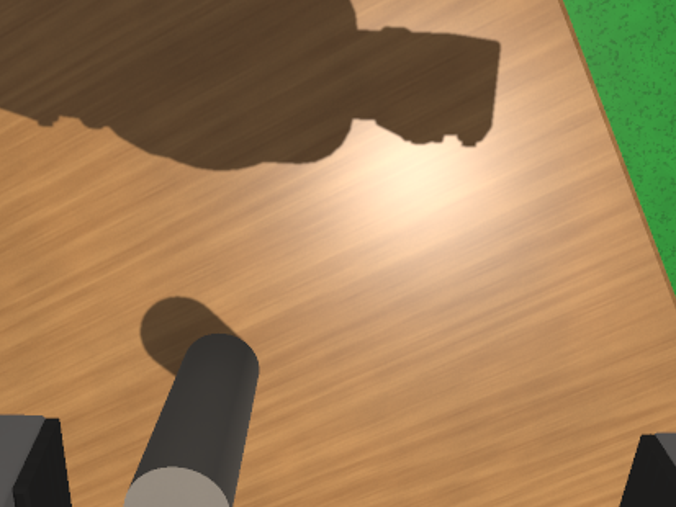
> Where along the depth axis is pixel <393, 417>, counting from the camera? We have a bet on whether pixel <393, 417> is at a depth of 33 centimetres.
29.4 centimetres.
